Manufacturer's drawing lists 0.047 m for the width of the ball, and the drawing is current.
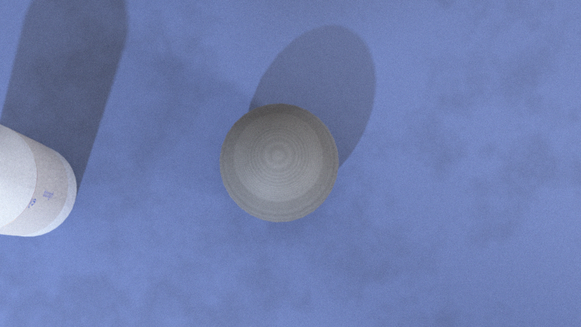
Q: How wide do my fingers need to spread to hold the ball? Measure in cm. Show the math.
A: Physical size ~ 4.7 cm (your figure)
Answer: 4.7 cm
